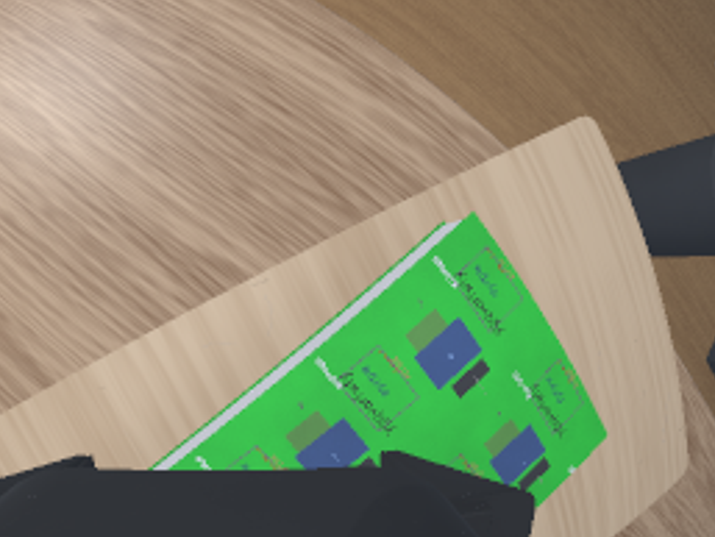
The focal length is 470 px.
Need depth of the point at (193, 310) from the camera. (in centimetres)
20.9 centimeters
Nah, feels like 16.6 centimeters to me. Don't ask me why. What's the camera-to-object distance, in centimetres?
20.9 centimeters
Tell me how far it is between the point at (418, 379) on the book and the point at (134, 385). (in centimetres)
13.4 centimeters
